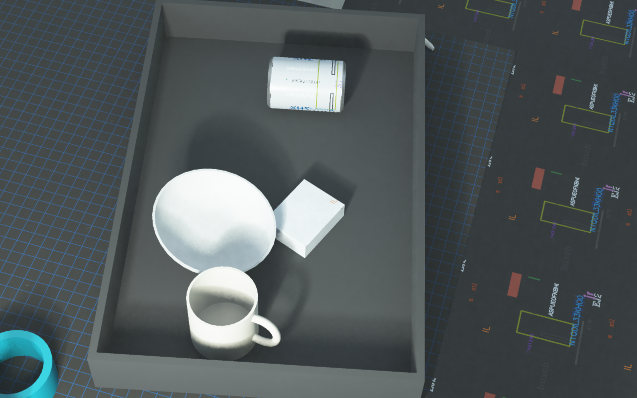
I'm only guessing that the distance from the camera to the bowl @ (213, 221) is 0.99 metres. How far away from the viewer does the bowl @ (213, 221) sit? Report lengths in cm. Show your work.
Actual size ~ 16.0 cm
Edge pixels: (153, 222), (275, 218)
Apparent size = sqrt((275 - 153)**2 + (222 - 218)**2) = 122 px
Focal length ~ 1130 px
Depth = focal length * actual size / apparent size = 1130 * 16.0 / 122 = 148.2 cm
